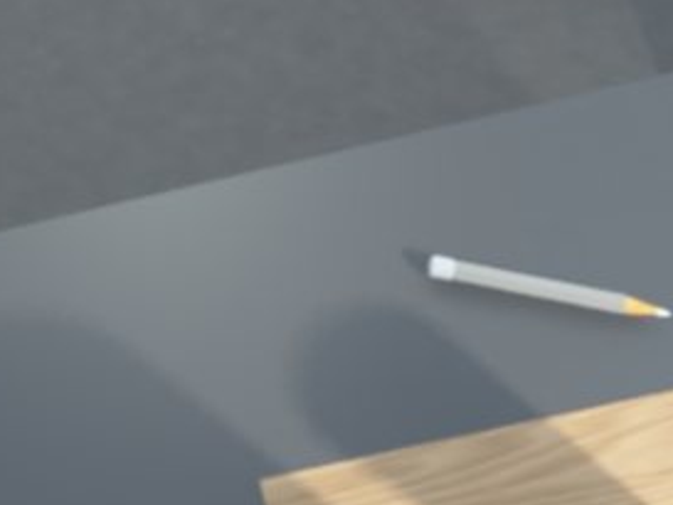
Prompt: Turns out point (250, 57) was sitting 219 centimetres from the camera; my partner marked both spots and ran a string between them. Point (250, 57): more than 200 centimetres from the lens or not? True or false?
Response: True.

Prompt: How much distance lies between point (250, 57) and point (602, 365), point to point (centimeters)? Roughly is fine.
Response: 193 centimetres.

